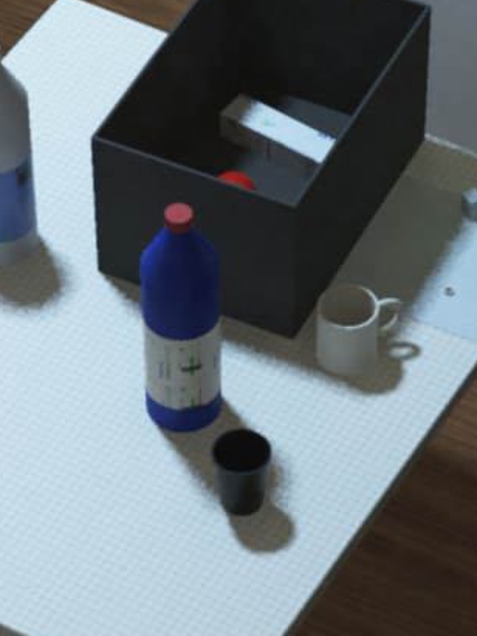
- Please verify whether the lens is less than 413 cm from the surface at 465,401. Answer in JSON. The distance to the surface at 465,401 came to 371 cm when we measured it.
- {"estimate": true}
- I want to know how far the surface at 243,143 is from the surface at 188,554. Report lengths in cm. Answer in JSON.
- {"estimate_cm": 52}
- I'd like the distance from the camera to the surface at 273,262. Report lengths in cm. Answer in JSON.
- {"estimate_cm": 303}
